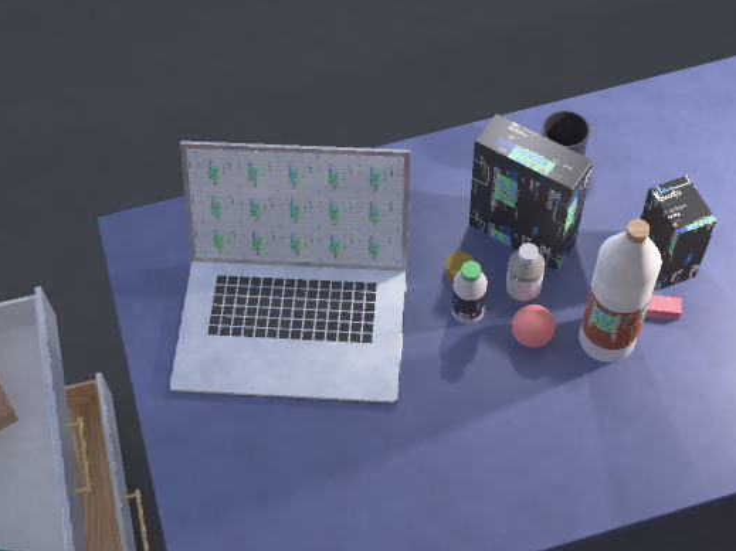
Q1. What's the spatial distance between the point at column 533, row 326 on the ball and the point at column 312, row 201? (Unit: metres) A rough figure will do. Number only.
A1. 0.4

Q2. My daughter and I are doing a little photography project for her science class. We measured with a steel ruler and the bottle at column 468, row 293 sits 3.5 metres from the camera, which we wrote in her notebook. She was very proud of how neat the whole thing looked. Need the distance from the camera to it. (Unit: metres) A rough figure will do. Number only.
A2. 3.5

